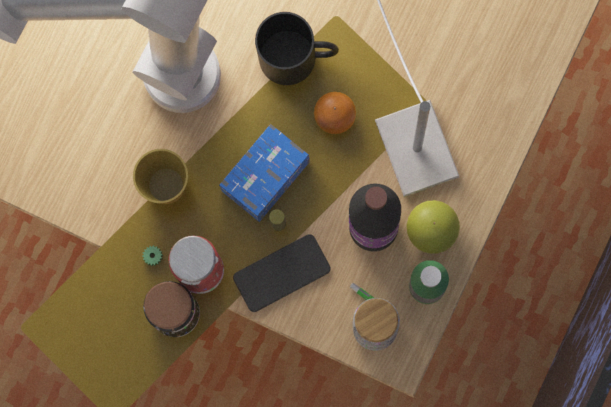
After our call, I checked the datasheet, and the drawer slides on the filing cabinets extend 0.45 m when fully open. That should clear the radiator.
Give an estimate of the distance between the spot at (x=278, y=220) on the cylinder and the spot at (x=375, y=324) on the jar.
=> 0.23 m
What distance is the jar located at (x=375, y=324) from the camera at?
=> 2.73 m
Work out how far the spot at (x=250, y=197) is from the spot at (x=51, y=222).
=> 0.32 m
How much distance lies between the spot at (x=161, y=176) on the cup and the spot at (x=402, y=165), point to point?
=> 0.37 m
